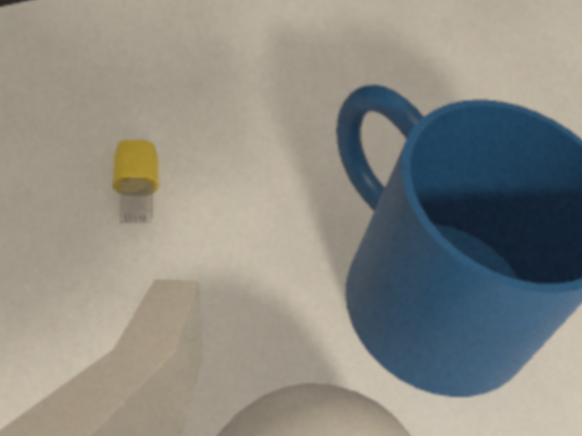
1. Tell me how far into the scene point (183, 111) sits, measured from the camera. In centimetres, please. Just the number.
34.9
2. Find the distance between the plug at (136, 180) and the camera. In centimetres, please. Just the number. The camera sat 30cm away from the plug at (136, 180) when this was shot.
30
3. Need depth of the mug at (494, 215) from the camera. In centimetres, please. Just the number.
30.9
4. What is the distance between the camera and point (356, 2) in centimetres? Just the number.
40.5
